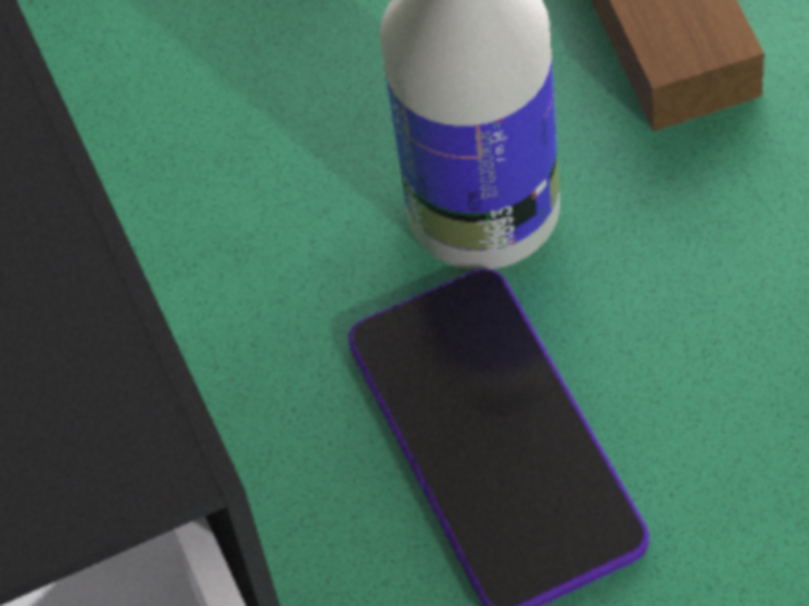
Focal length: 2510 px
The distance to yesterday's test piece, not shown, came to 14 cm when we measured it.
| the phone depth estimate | 103 cm |
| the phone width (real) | 7.3 cm |
